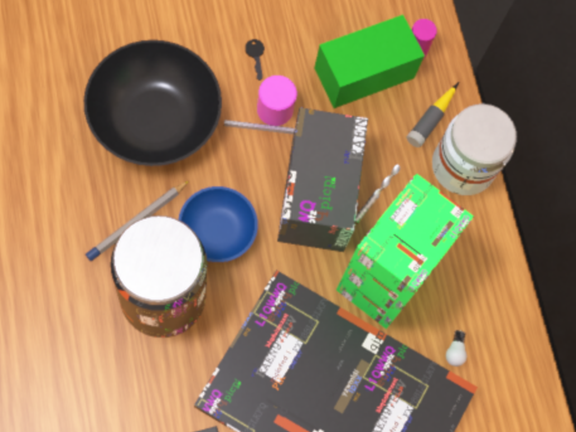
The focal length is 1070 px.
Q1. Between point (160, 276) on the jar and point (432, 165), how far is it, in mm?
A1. 349 millimeters

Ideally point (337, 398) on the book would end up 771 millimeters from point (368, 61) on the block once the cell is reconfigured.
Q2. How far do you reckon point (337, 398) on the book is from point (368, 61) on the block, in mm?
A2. 350 millimeters

